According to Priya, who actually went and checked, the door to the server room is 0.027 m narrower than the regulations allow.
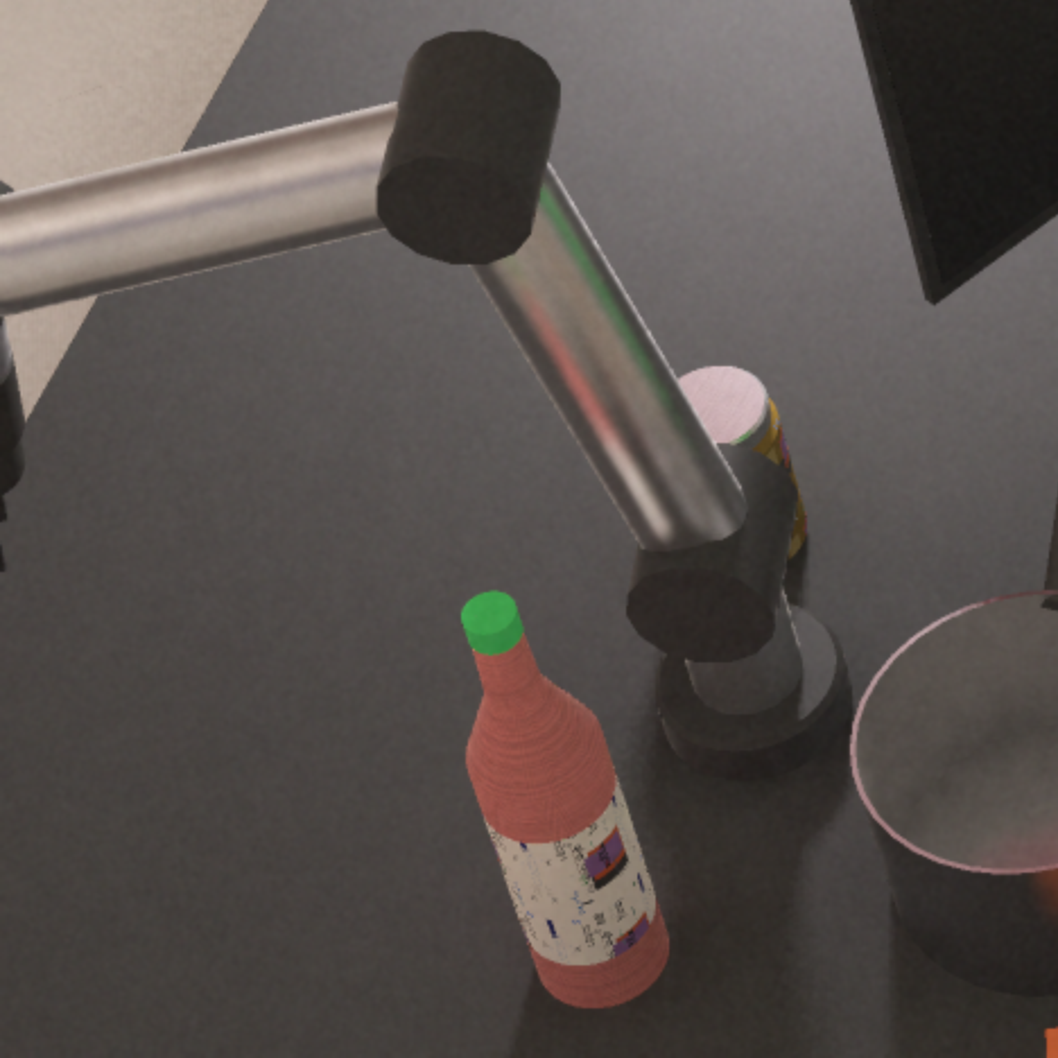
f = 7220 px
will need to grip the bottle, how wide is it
About 0.07 m.
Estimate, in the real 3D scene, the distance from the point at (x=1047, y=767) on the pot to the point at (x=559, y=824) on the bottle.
About 0.32 m.
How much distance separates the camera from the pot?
About 4.09 m.
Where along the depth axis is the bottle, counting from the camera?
About 3.92 m.
